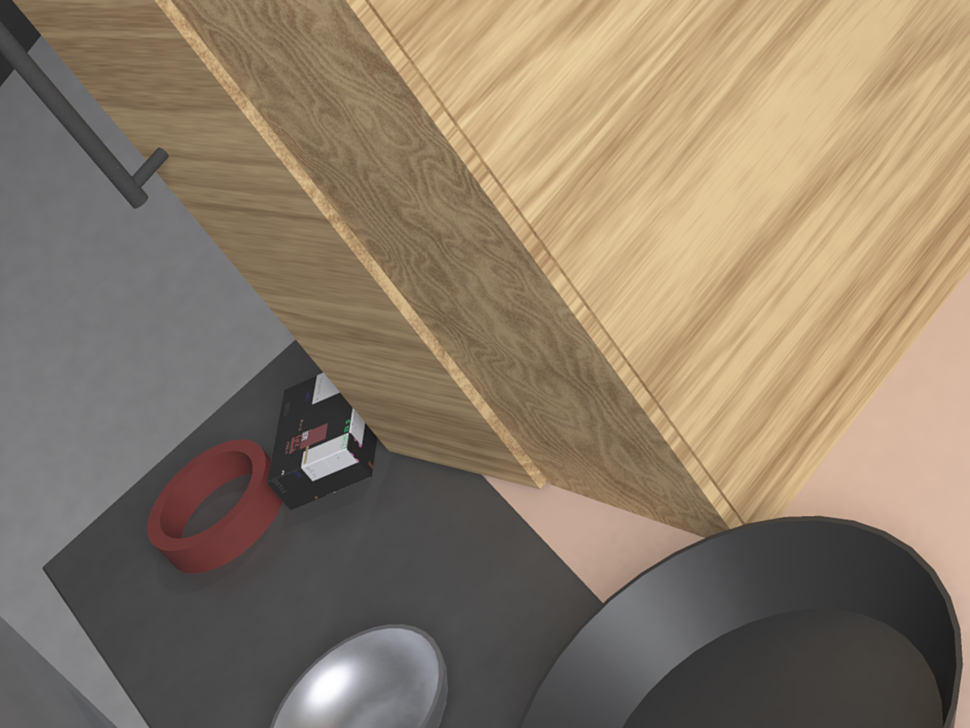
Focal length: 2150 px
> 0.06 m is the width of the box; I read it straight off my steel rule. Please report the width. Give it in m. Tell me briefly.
0.06 m wide.
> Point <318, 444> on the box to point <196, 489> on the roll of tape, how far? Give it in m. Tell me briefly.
It comes to 0.11 m.
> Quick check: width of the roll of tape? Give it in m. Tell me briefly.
0.09 m
